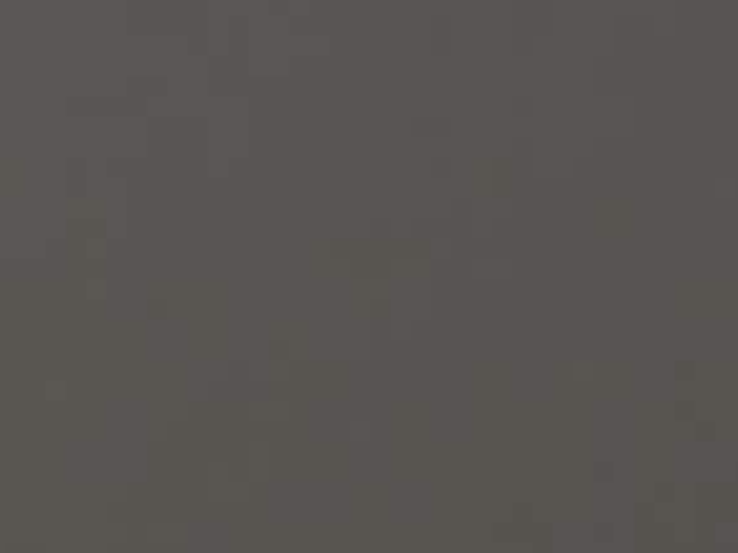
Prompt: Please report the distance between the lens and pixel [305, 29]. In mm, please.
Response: Approximately 630 millimetres.

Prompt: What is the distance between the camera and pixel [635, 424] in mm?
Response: Looks like 644 millimetres.

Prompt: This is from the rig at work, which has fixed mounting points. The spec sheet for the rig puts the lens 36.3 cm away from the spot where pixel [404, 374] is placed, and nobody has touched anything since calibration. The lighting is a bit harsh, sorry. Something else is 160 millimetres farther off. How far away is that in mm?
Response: That would be 523 millimetres.

